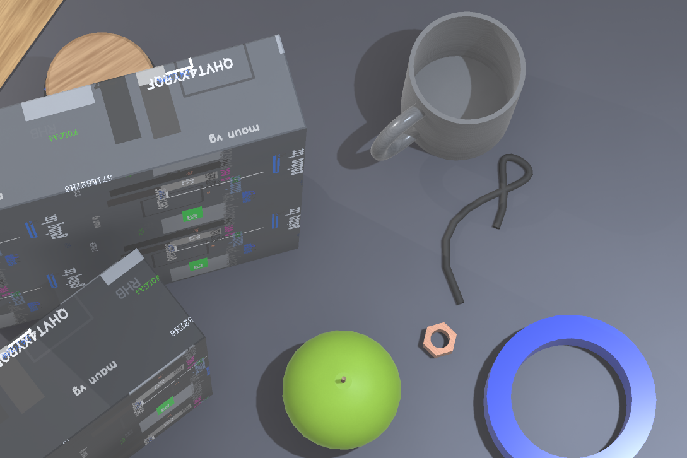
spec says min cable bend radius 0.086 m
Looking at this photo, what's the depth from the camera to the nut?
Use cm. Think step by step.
Physical size ≈ 1.9 cm
Edge pixels: (424, 336), (454, 343)
Apparent size = sqrt((454 - 424)^2 + (343 - 336)^2) = 31 px
Focal length ≈ 2480 px
Distance = focal length * physical size / apparent size = 2480 * 1.9 / 31 = 152.0 cm
